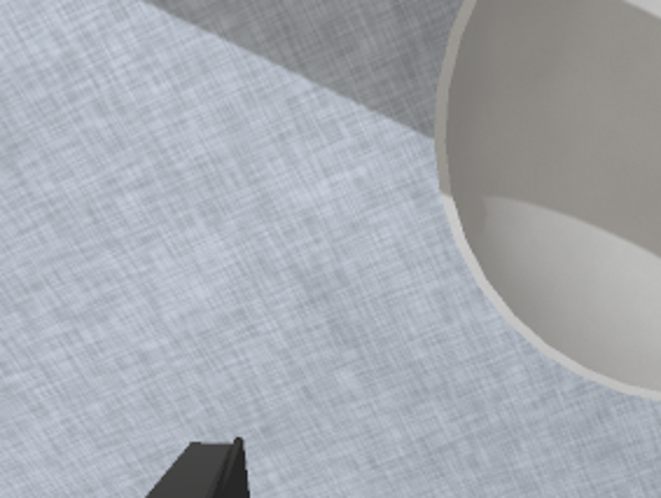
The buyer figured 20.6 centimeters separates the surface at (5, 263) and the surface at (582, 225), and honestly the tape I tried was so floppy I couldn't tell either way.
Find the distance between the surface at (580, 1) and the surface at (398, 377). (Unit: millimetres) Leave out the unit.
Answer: 137
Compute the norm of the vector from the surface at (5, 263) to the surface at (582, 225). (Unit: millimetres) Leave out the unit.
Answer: 186
